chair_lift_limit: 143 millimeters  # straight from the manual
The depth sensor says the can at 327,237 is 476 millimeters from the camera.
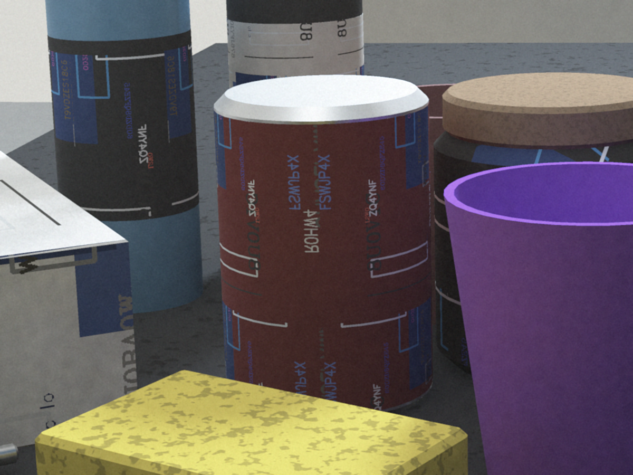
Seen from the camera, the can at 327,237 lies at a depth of 476 millimeters.
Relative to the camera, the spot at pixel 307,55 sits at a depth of 617 millimeters.
